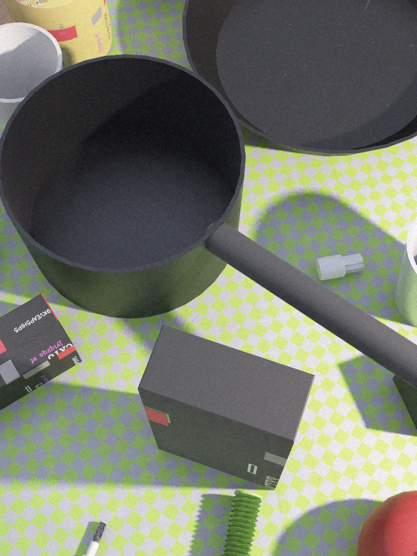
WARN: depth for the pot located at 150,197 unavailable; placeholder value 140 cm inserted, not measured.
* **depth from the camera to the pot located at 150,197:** 67.2 cm
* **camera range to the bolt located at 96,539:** 57.2 cm
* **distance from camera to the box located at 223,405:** 44.4 cm
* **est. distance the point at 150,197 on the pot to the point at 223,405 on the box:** 26.8 cm
